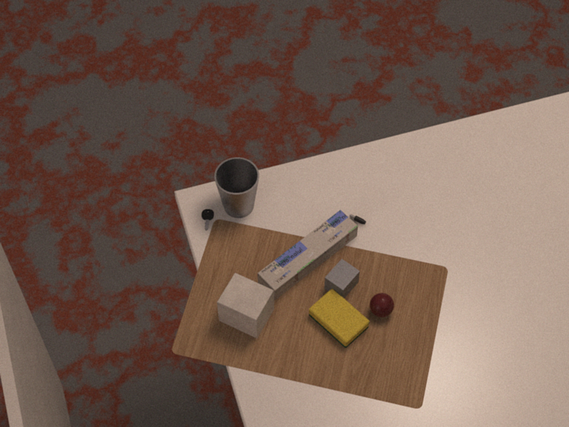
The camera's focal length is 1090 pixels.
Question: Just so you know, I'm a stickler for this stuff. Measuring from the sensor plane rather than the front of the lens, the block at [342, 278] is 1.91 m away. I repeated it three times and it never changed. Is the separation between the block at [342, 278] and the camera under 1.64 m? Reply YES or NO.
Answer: NO

